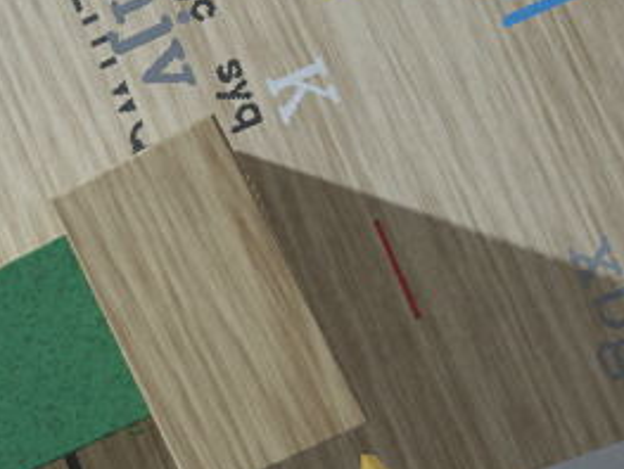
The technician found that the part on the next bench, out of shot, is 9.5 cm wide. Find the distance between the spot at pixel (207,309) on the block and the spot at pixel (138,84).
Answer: ~10.9 cm
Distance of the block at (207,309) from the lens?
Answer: ~19.2 cm
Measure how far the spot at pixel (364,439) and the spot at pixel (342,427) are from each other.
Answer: ~7.5 cm
